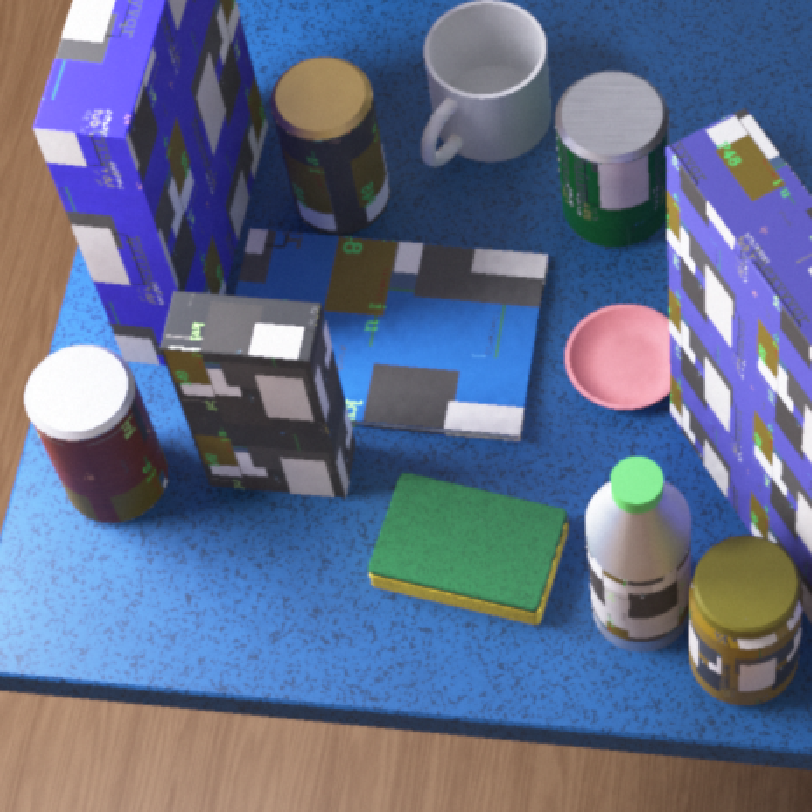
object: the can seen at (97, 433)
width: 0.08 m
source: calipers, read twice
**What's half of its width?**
0.04 m

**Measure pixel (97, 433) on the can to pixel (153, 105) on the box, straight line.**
0.25 m

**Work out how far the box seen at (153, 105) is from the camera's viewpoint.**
1.84 m

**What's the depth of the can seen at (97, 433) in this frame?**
1.87 m

